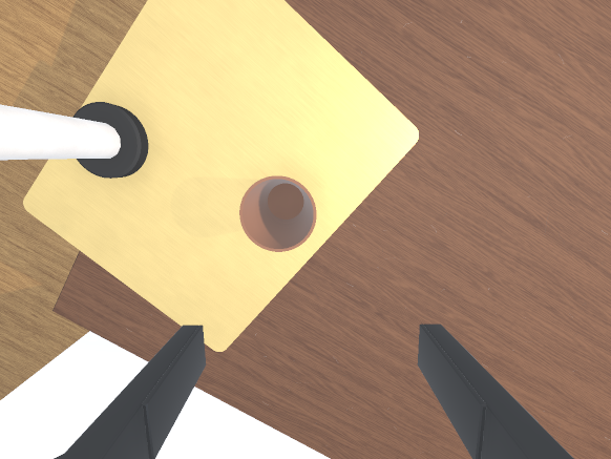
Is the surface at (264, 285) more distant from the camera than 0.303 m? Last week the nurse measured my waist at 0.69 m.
yes
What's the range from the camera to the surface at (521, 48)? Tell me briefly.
0.348 m, roughly.
